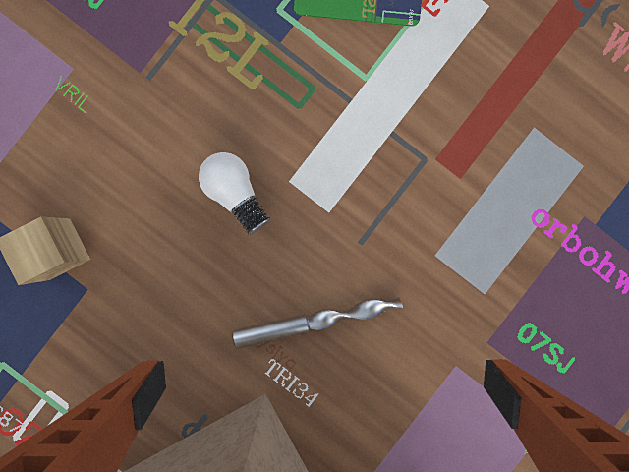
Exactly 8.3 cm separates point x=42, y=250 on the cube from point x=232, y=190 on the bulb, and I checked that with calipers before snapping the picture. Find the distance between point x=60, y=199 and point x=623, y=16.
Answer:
Roughly 28 cm.
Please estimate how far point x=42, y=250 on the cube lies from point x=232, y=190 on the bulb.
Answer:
8.3 cm.
